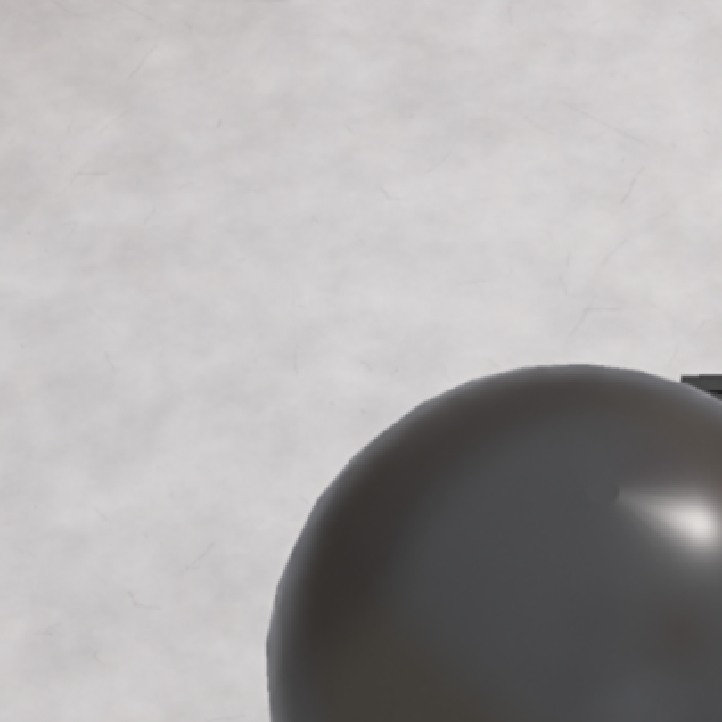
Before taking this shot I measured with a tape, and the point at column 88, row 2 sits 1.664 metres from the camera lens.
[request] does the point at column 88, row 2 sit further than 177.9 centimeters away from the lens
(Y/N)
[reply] N
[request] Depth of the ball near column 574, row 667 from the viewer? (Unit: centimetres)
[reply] The camera is 19.5 centimeters from the ball near column 574, row 667.
